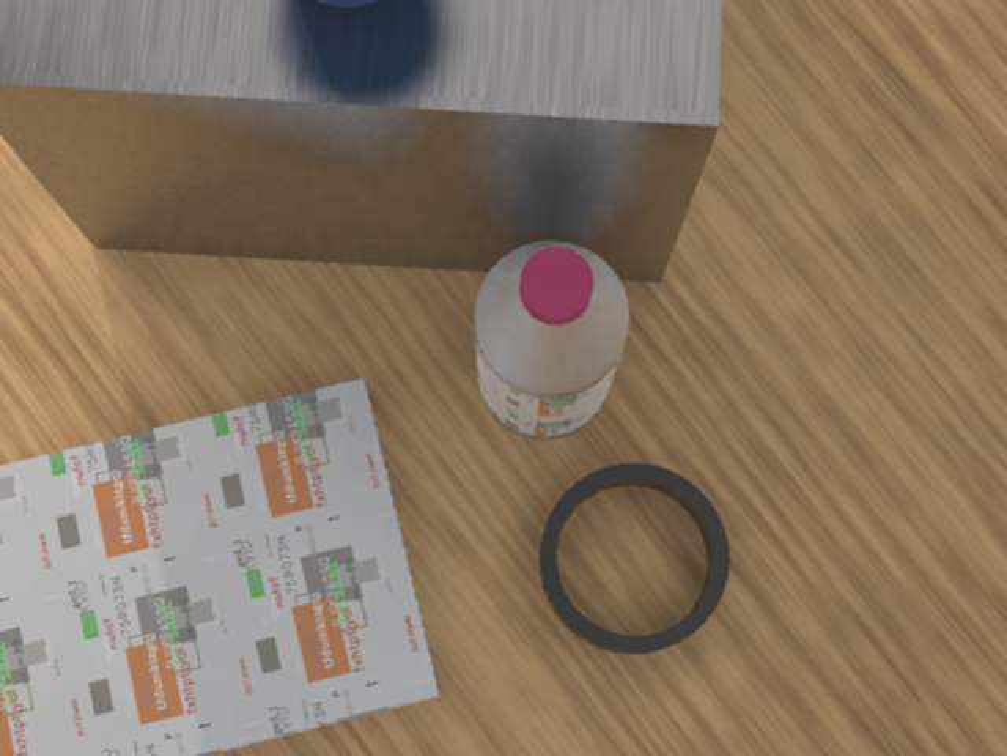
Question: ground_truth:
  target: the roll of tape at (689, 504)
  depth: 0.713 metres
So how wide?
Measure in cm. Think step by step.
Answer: Depth ≈ 71.3 cm (as stated)
Edges: (540, 559), (729, 559)
Apparent span = 729 - 540 = 189 px
Focal length ≈ 1690 px
Physical span = depth · apparent span / focal length = 71.3 · 189 / 1690 = 8.0 cm
